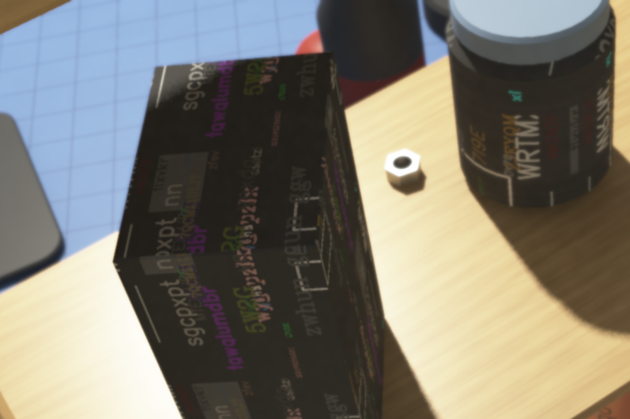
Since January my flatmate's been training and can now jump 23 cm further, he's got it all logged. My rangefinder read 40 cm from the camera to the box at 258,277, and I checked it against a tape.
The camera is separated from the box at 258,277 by 40 cm.
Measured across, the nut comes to 1.7 cm.
